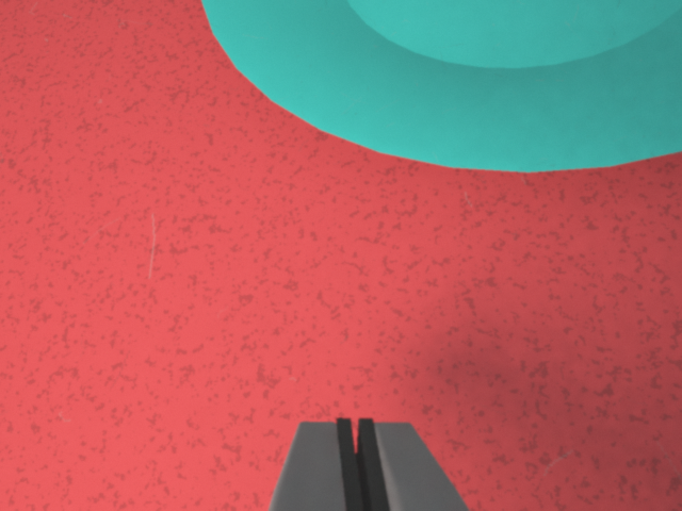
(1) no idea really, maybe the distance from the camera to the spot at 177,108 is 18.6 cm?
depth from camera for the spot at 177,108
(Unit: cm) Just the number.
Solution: 18.3
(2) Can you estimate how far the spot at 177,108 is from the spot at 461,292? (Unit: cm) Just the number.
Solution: 10
